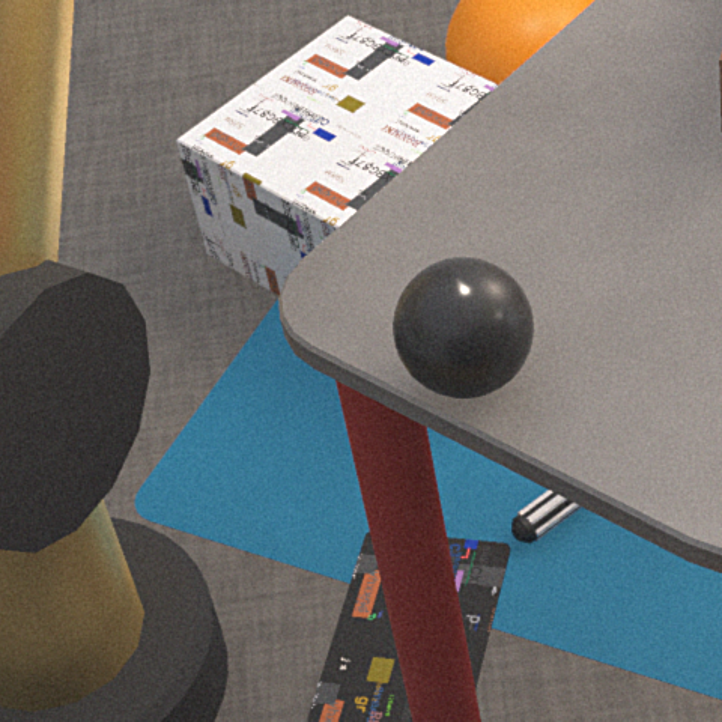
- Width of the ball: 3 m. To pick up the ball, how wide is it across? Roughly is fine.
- That 3 m doesn't fit this picture. I'd estimate 3 centimetres.
